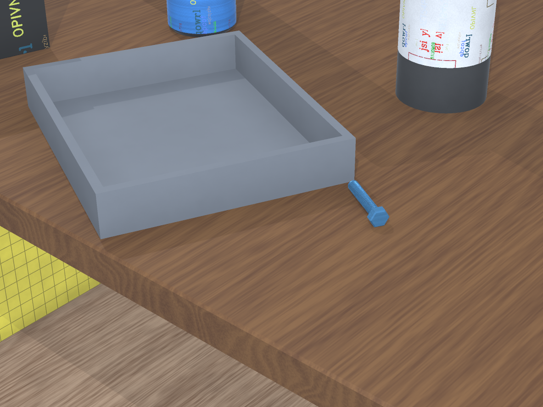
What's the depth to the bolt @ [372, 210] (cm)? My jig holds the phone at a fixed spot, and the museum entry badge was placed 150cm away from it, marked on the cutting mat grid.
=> 71.9cm
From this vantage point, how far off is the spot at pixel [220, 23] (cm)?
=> 100.7cm
